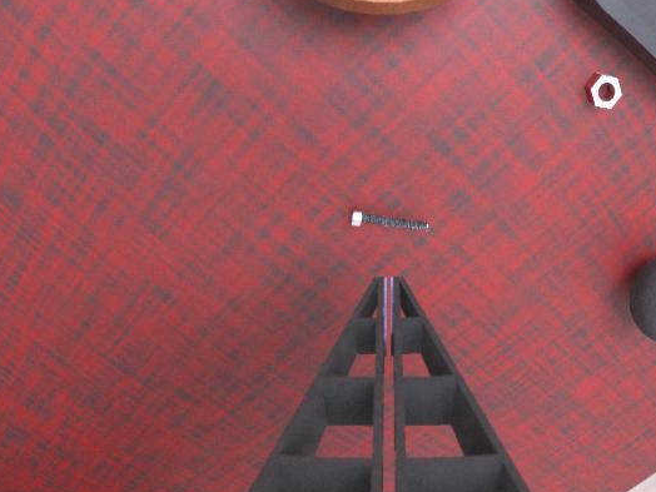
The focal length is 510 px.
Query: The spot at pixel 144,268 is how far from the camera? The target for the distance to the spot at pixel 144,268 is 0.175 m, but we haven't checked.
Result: Roughly 0.219 m.
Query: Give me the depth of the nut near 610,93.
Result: Roughly 0.177 m.
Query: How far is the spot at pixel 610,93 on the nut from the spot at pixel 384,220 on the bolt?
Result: Roughly 0.107 m.
